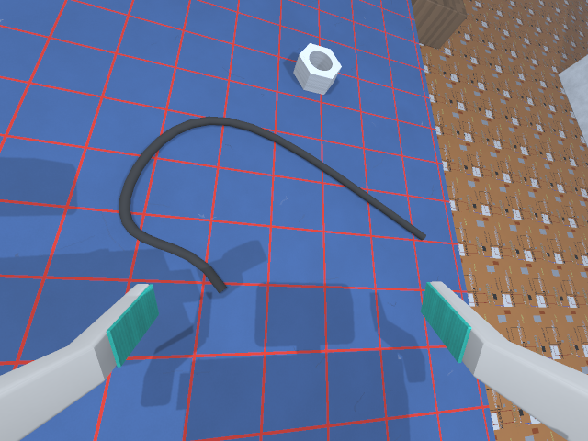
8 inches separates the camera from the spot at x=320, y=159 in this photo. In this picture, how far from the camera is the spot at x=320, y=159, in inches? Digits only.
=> 8
